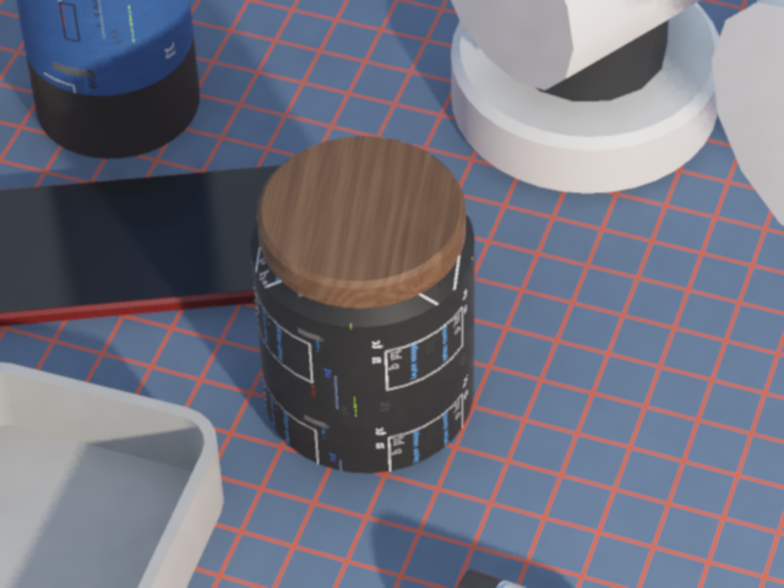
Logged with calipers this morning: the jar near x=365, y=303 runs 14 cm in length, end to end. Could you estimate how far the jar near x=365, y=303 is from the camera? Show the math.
Real size: about 14.0 cm (as stated)
Endpoints: (362, 136), (362, 472)
Apparent size = 472 - 136 = 336 px
Focal length: about 2610 px
Depth = focal length * real size / apparent size = 2610 * 14.0 / 336 = 108.8 cm
